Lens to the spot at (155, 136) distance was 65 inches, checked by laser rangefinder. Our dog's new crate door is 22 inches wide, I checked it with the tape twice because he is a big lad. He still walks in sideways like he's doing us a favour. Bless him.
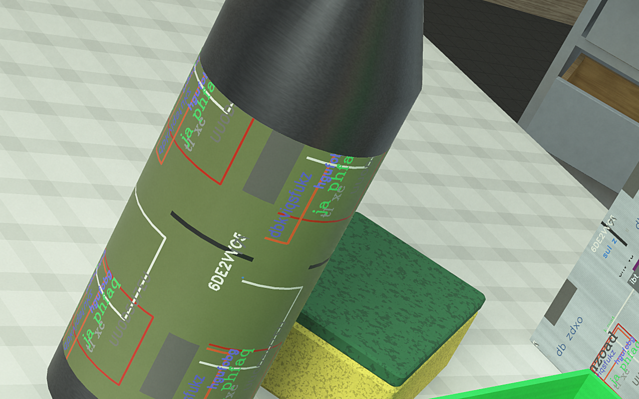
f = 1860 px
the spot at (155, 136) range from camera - 65 inches
